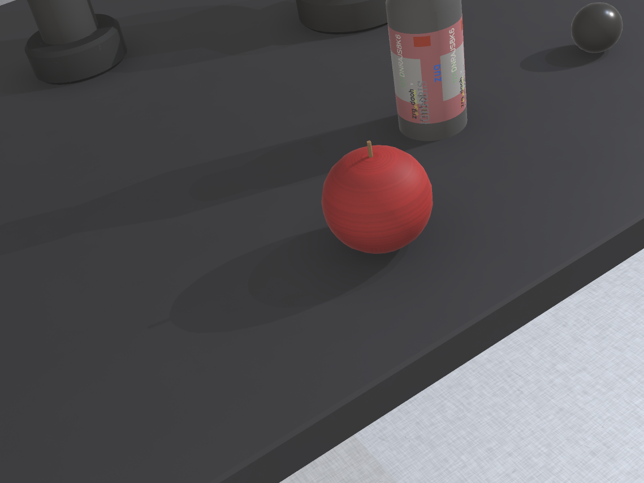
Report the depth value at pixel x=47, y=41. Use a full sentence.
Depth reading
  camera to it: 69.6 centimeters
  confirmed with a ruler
The distance from the camera to pixel x=47, y=41 is 69.6 centimeters.
